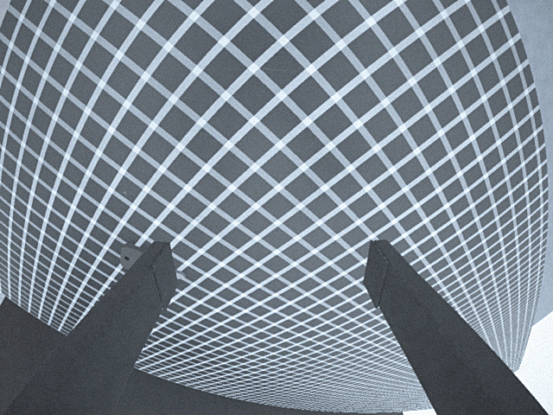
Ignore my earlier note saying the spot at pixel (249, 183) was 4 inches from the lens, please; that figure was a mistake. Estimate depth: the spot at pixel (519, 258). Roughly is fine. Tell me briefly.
7 inches or so.
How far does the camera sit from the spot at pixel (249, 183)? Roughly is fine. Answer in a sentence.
The spot at pixel (249, 183) sits about 5 inches away.
